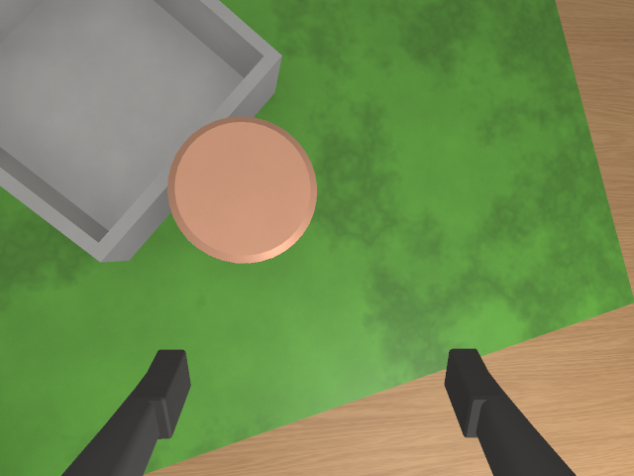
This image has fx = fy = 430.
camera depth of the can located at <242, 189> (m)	0.211
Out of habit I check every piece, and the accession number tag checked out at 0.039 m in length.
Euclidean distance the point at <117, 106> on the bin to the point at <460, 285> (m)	0.292
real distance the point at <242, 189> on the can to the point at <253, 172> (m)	0.01
